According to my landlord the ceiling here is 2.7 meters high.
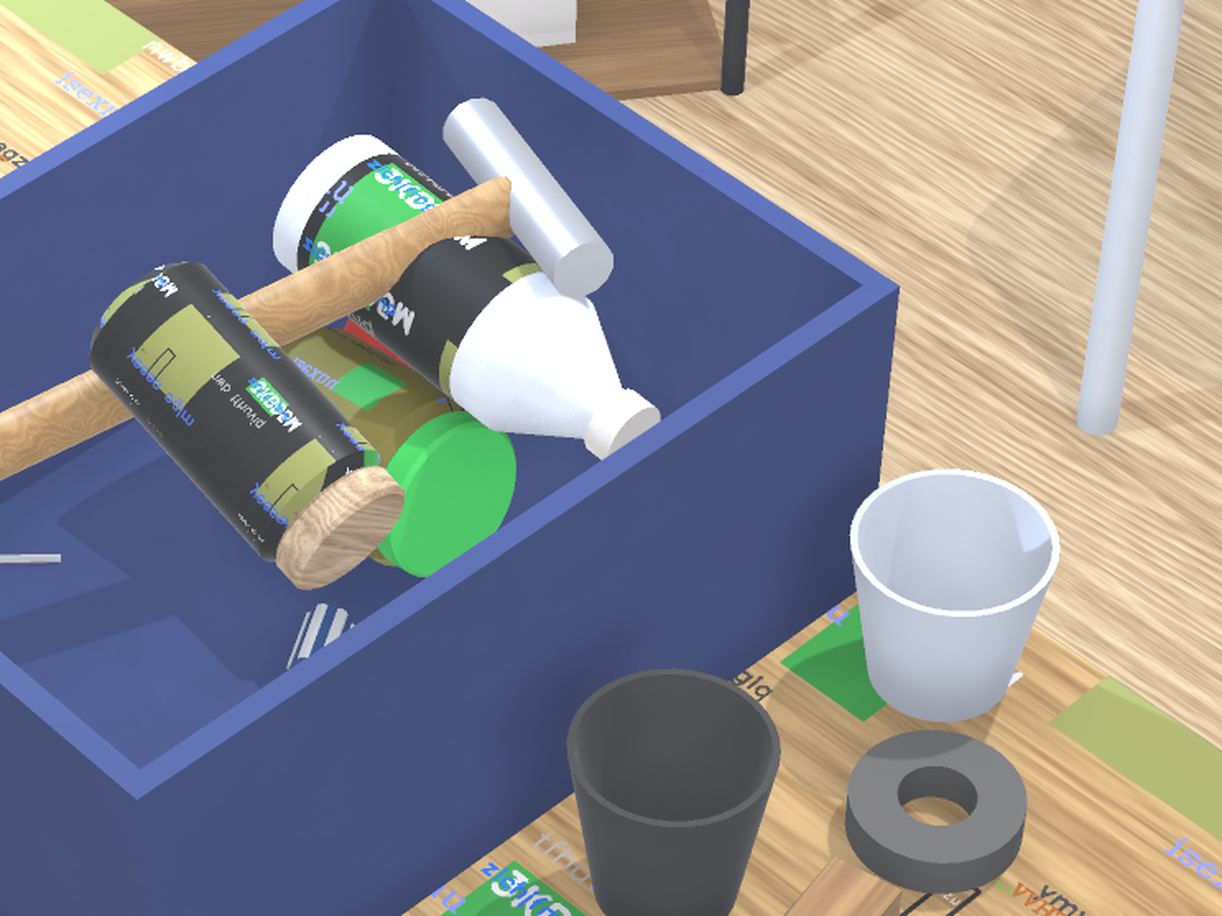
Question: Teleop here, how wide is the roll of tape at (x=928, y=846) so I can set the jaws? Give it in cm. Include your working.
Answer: Depth ≈ 173.7 cm
Endpoints: (848, 802), (1023, 821)
Apparent size = √((1023 - 848)² + (821 - 802)²) = 176 px
Focal length ≈ 4330 px
Real size = depth × apparent size / focal length = 173.7 × 176 / 4330 = 7.1 cm
